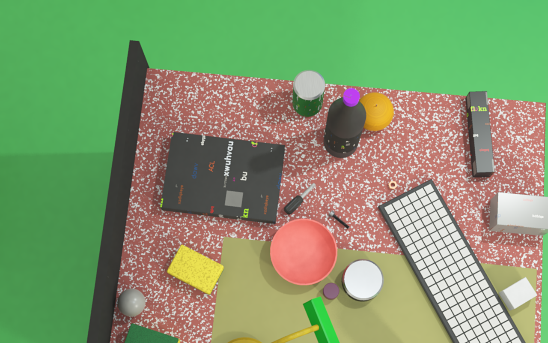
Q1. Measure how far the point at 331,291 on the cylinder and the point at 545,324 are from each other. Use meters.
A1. 1

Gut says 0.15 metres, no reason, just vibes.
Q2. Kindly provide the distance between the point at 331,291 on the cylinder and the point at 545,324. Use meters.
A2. 1

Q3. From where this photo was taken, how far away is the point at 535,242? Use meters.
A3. 1.93

